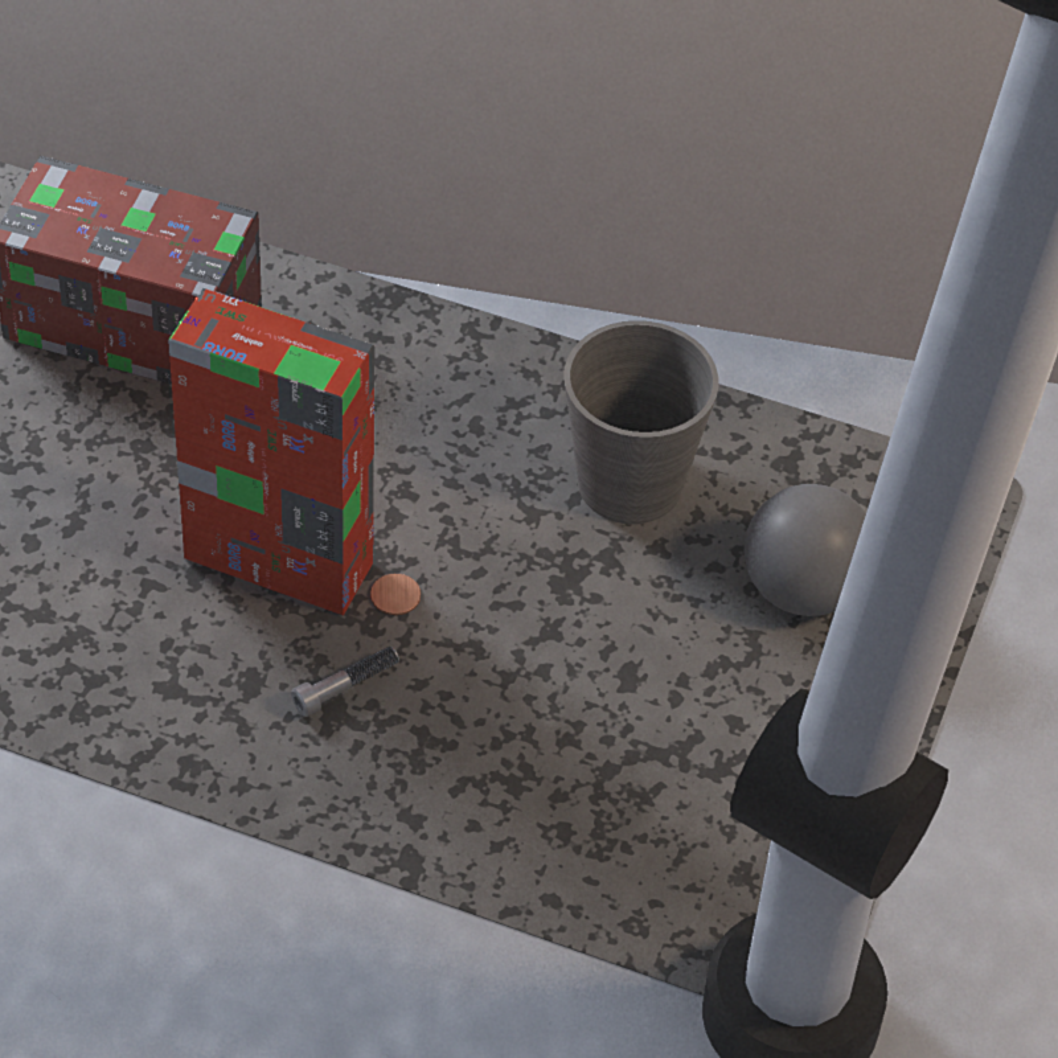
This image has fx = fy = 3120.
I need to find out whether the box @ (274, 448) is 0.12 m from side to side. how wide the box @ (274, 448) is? 0.1 m.
